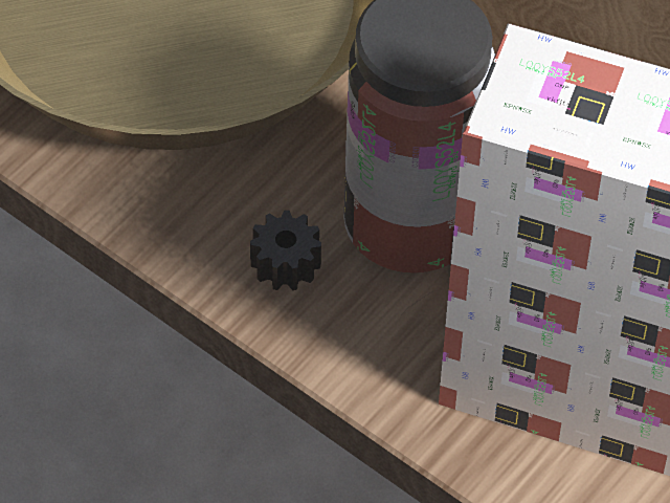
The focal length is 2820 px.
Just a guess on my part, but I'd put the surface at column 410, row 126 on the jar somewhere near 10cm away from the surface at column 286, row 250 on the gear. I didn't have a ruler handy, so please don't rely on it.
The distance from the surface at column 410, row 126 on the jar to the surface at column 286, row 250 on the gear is 11.7cm.
